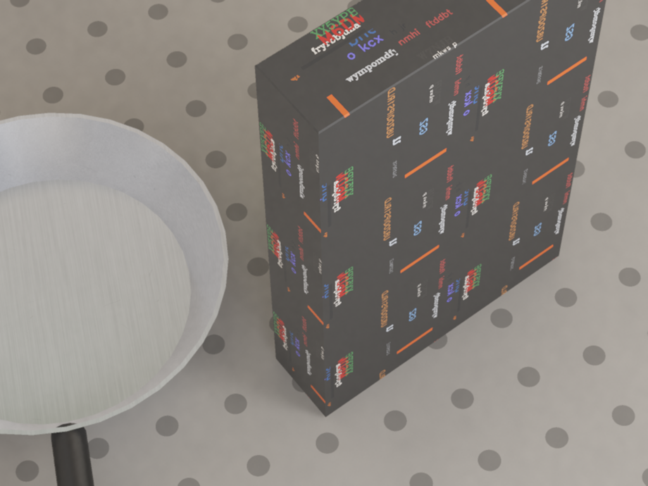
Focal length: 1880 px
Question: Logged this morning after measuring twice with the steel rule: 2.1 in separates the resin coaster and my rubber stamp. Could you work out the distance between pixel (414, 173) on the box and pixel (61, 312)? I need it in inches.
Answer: 12.4

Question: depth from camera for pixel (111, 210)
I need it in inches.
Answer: 50.2

